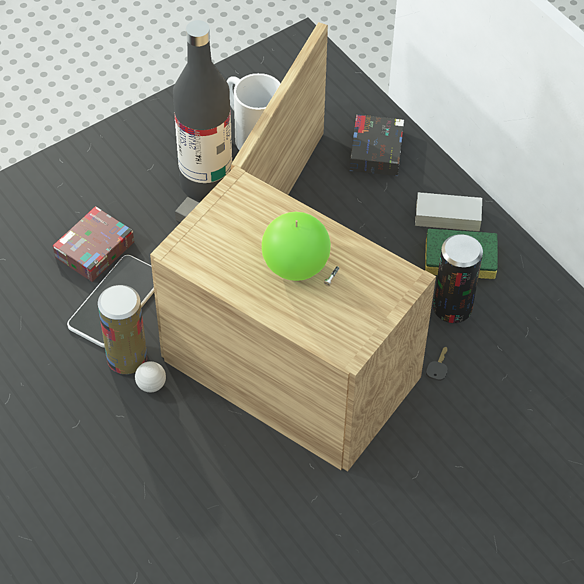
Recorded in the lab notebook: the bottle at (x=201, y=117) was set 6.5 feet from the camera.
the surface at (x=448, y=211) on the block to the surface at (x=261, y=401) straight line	1.4 feet
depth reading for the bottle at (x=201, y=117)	6.5 feet
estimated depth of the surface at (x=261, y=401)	6.1 feet
